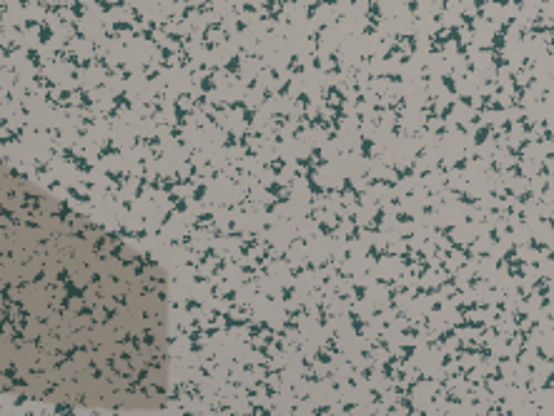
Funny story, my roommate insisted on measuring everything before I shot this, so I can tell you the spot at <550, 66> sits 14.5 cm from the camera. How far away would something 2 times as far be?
Going by the figure you gave, it's 29 cm.
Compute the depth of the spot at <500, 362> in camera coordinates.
Depth: 15.4 cm.
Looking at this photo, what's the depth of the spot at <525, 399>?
That's 15.5 cm.
